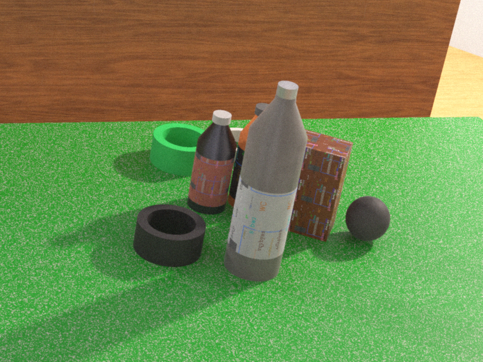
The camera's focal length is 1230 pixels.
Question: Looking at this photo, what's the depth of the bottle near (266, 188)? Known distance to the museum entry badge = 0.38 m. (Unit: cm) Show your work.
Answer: Real size ≈ 8.6 cm
Endpoints: (240, 175), (297, 186)
Size in pixels = √((297 − 240)² + (186 − 175)²) = 58 px
Depth = focal length × real size ÷ size in pixels = 1230 × 8.6 ÷ 58 = 182.4 cm
